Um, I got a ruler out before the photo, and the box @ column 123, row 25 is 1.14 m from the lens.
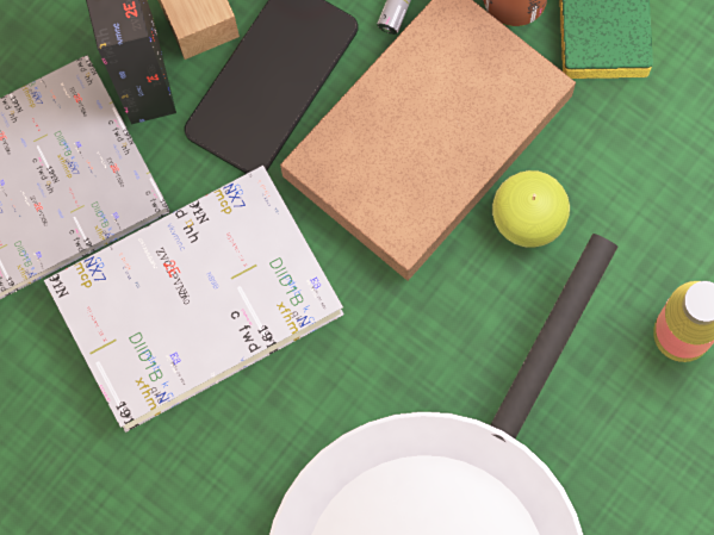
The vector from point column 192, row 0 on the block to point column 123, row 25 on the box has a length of 0.13 m.
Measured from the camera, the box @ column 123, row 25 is 1.14 m away.
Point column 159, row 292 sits 1.22 m from the camera.
